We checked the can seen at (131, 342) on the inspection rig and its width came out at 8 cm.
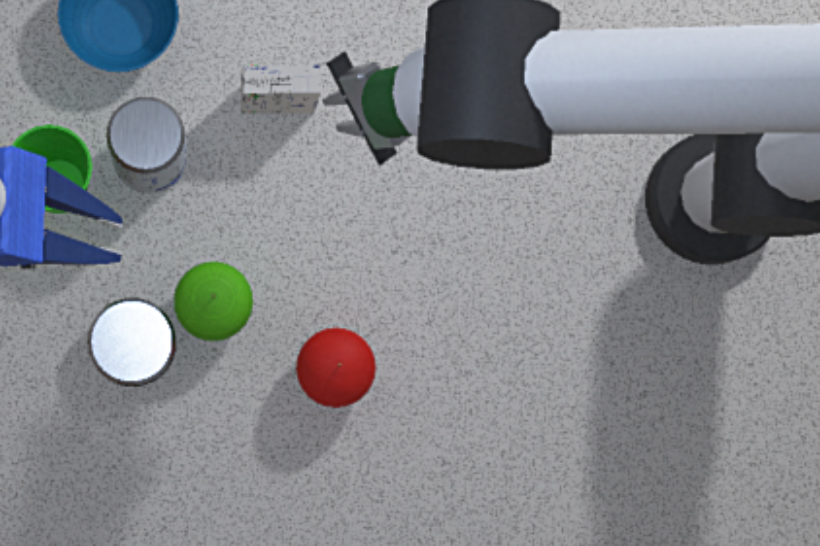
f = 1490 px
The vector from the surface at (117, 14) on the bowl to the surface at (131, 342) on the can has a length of 32 cm.
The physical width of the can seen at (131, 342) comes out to 8 cm.
